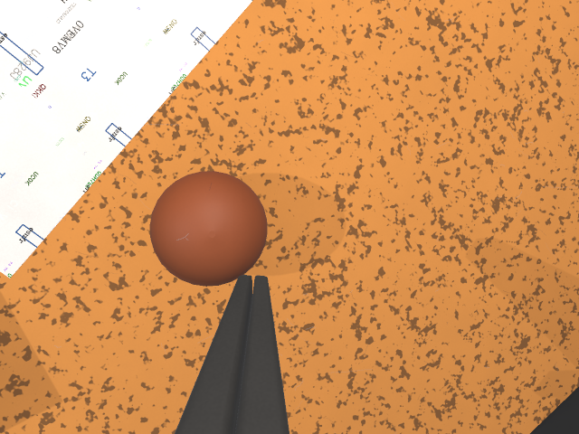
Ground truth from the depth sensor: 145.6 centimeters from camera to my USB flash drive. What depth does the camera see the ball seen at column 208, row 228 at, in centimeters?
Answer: 18.9 centimeters.
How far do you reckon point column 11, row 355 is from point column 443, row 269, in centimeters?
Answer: 25 centimeters.
